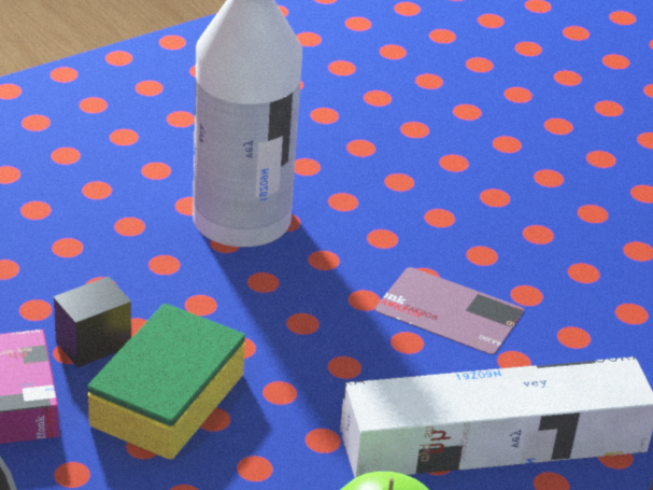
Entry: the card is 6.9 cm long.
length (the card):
6.9 cm
